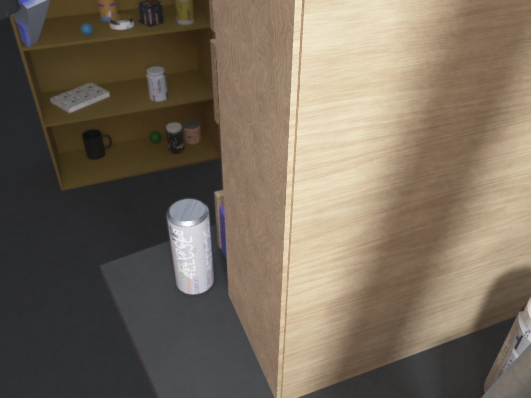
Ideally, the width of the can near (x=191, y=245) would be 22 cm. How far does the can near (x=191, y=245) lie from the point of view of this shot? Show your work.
Real span ~ 5.1 cm
Opposite edges: (172, 249), (211, 244)
Span in the image = sqrt((211 - 172)**2 + (249 - 244)**2) = 39 px
Focal length ~ 510 px
Depth = focal length * real span / span in the image = 510 * 5.1 / 39 = 66.7 cm
